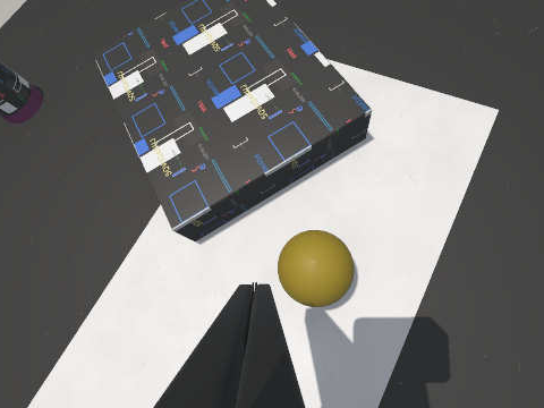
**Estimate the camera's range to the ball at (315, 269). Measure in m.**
0.196 m

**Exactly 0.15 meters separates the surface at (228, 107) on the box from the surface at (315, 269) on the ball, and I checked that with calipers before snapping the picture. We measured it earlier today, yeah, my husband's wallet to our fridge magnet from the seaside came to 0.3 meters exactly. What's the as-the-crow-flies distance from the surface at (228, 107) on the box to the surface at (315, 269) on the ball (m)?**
0.15 m

